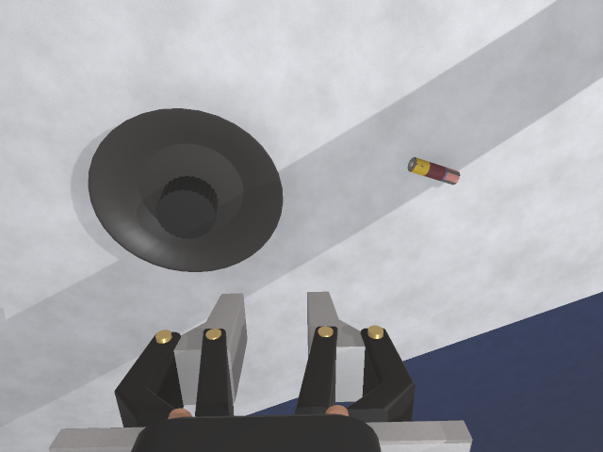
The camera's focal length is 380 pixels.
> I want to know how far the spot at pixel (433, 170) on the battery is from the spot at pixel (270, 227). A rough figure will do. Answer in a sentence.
The spot at pixel (433, 170) on the battery and the spot at pixel (270, 227) are 0.16 m apart.
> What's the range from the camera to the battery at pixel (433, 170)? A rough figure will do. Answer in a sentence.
Along the camera's viewing axis, the battery at pixel (433, 170) is 0.36 m out.
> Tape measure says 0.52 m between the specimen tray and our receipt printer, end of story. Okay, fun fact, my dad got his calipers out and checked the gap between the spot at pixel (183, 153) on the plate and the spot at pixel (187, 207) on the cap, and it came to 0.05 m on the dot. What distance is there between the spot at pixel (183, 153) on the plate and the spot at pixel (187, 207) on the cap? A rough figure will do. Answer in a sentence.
Measured in 3D, the distance from the spot at pixel (183, 153) on the plate to the spot at pixel (187, 207) on the cap is 0.05 m.
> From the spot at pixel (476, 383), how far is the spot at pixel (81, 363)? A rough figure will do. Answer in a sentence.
The Euclidean distance from the spot at pixel (476, 383) to the spot at pixel (81, 363) measures 2 m.
